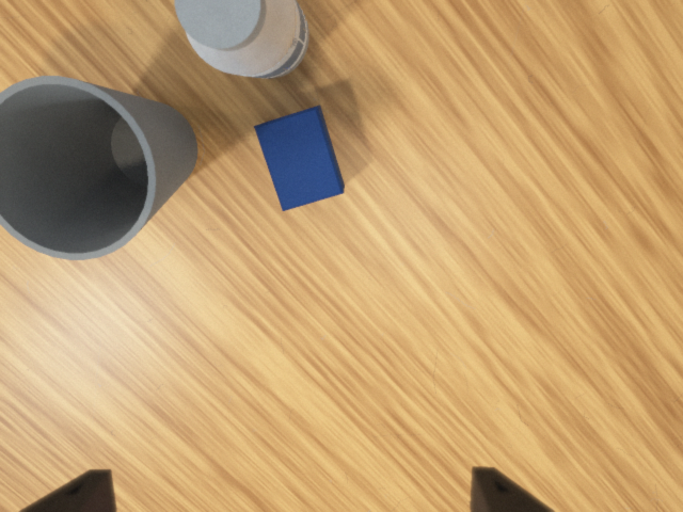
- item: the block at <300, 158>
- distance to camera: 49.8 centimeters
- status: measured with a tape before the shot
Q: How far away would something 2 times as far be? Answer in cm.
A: Going by the figure you gave, it's 99.6 centimeters.
